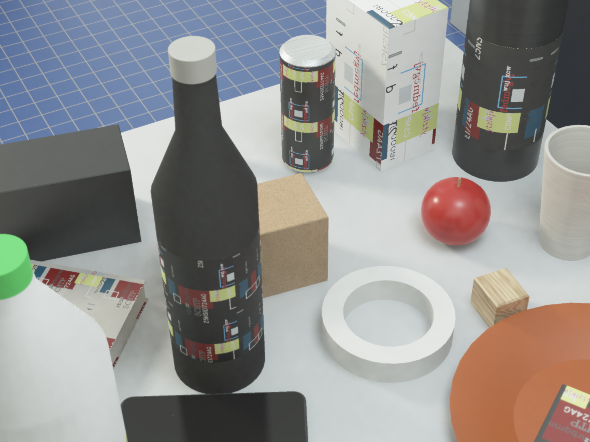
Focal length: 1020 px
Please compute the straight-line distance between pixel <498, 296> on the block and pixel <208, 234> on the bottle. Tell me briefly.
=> Close to 27.9 cm.
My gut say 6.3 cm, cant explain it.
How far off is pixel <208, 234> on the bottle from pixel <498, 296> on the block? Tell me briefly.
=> ~27.9 cm
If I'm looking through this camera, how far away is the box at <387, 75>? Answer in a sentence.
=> The camera is 95.2 cm from the box at <387, 75>.
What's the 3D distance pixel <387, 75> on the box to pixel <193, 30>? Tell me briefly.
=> Somewhere around 186.5 cm.
